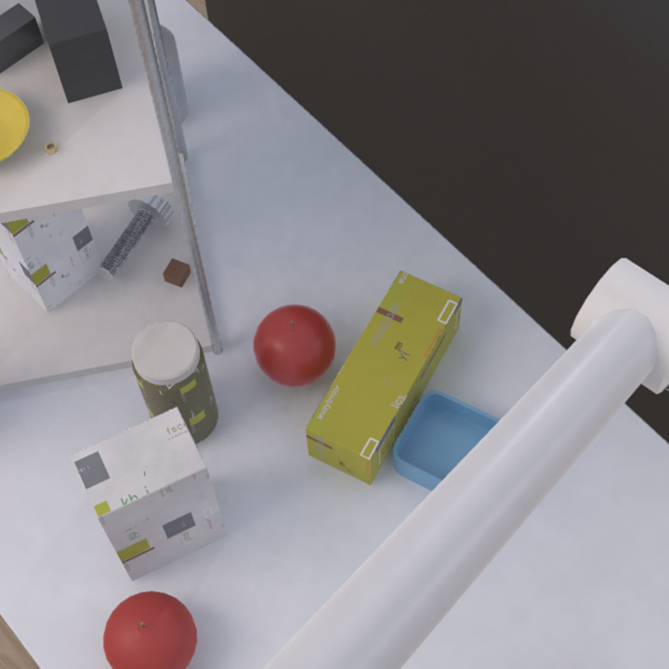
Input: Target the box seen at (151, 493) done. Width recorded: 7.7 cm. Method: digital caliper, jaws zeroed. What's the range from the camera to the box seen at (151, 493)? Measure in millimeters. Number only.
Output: 829
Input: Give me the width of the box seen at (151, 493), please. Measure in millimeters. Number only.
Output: 77
